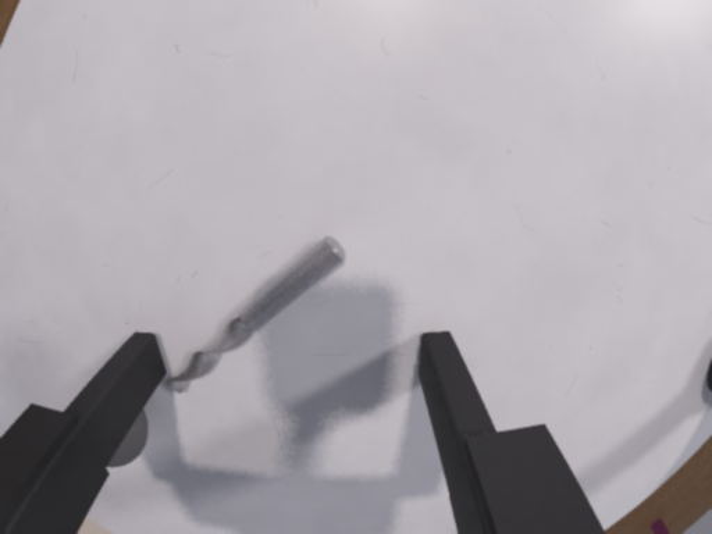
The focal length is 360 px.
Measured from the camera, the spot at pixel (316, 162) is 10.6 cm away.
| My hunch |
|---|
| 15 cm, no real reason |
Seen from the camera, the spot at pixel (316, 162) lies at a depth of 10.6 cm.
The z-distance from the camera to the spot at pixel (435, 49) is 9.3 cm.
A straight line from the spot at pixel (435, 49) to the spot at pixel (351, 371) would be 11.7 cm long.
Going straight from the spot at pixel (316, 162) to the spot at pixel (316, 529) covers 20.8 cm.
